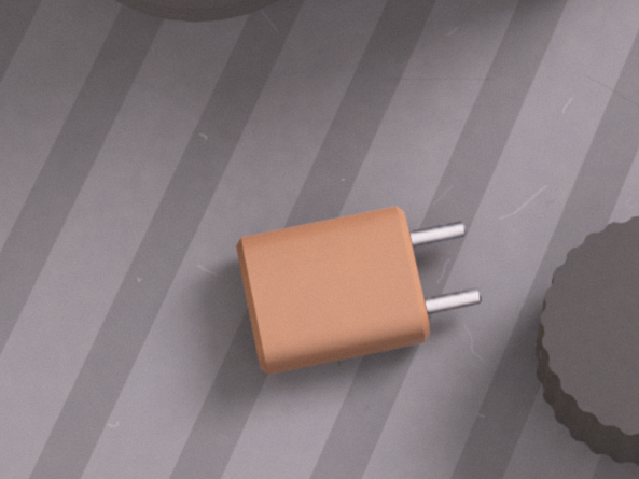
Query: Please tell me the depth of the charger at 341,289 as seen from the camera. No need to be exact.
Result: 61 cm
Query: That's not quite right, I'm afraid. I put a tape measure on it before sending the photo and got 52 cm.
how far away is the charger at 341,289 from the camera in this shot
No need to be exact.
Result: 52 cm
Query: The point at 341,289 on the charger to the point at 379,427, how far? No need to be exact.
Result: 3 cm
